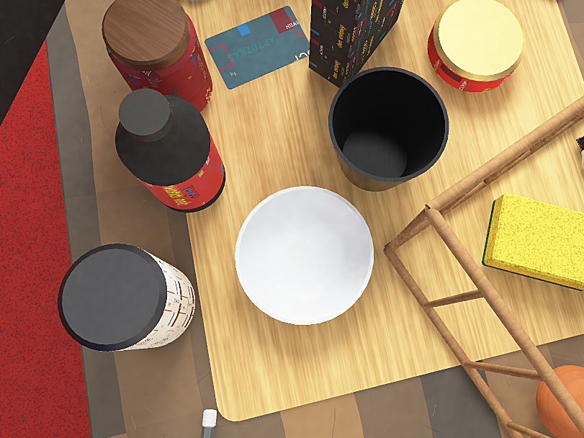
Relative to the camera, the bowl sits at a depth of 0.519 m.
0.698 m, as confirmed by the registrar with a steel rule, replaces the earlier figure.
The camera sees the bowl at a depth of 0.698 m.
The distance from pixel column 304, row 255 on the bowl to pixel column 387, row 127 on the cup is 0.181 m.
